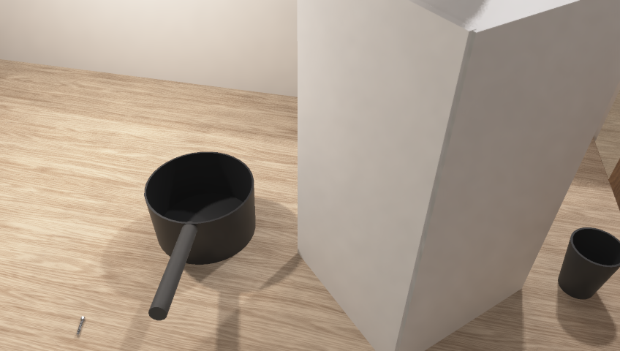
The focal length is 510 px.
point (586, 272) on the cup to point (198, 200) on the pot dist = 62.3 centimeters
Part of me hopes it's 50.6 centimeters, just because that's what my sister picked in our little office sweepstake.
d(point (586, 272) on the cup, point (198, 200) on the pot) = 62.3 centimeters
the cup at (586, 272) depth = 71.1 centimeters
